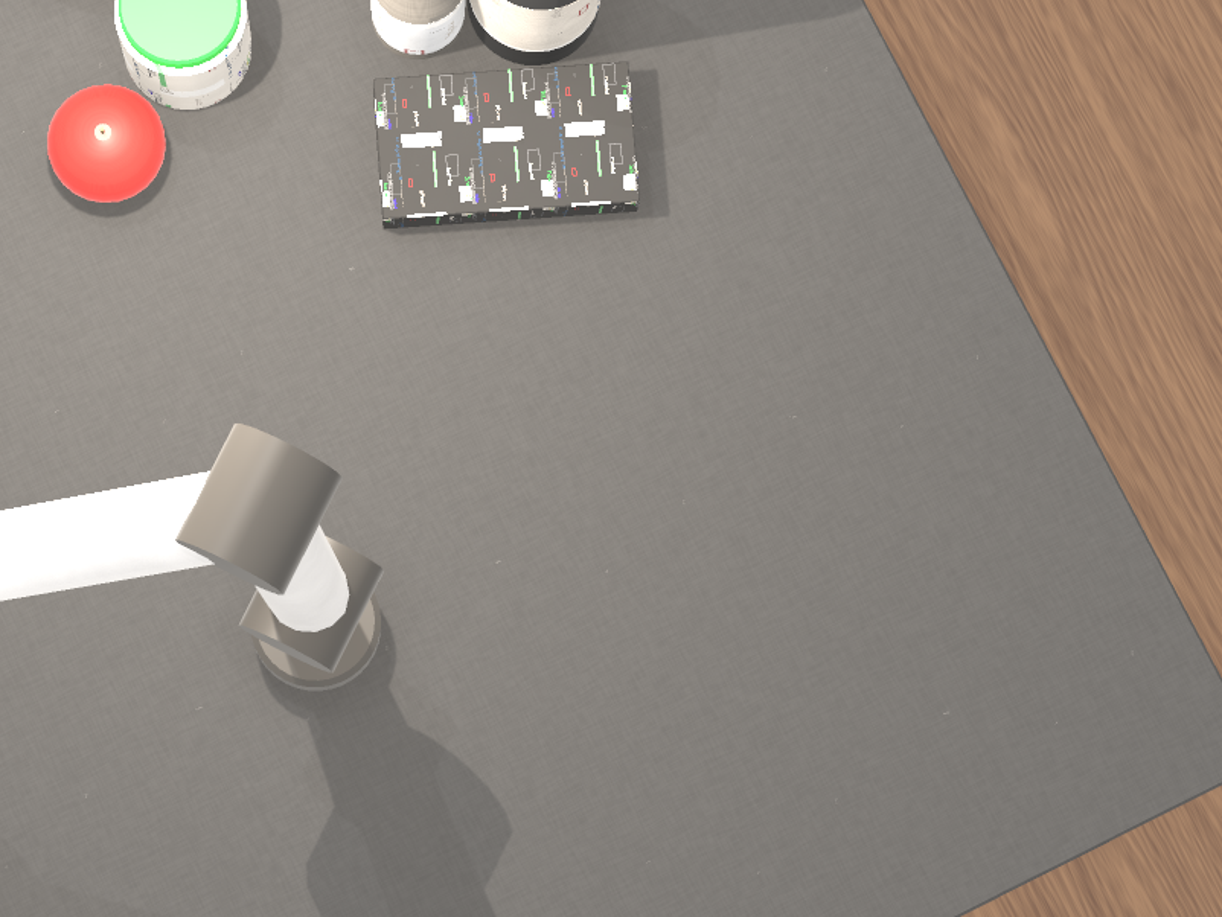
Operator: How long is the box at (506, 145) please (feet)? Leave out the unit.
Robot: 0.5
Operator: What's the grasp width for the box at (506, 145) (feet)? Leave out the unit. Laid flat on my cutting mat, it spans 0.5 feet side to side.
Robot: 0.5
